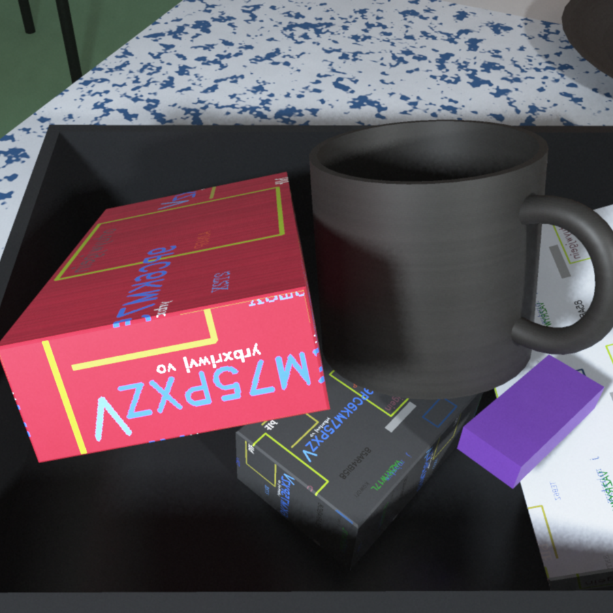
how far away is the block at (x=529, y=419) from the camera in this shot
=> It's about 10.8 inches away.
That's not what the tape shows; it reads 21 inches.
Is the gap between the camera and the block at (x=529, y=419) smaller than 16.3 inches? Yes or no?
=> No.
